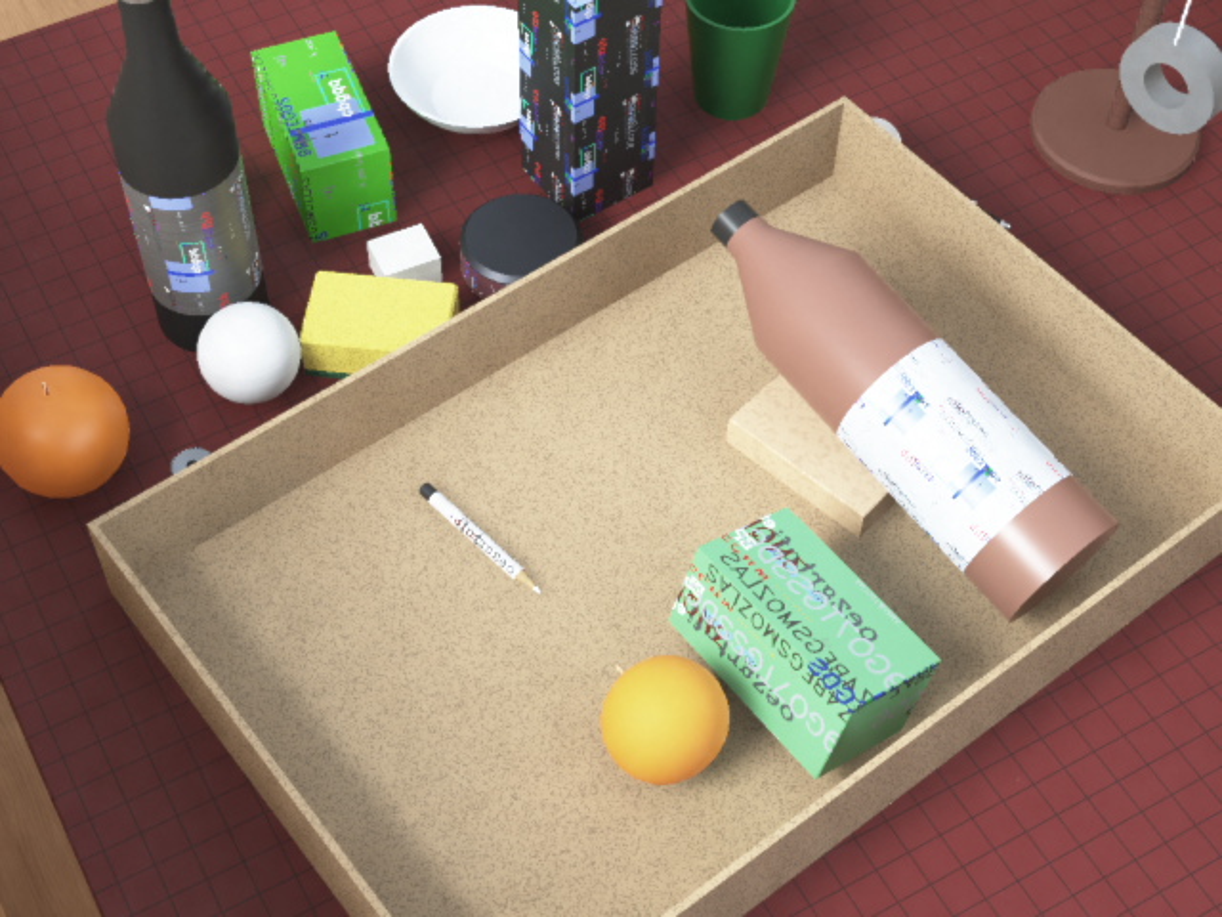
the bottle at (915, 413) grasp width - 8.6 cm
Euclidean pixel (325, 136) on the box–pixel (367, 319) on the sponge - 14.4 cm
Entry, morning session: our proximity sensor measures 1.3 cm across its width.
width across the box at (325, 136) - 7.6 cm
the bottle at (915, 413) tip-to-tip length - 31.4 cm
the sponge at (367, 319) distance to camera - 128.1 cm
